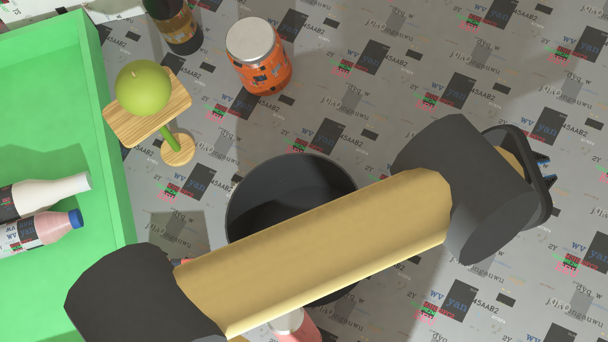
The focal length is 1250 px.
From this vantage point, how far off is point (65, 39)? about 207.3 cm
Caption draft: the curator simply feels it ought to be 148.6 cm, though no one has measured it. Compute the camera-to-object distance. about 207.3 cm
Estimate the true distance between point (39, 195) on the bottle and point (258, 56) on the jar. about 40.4 cm
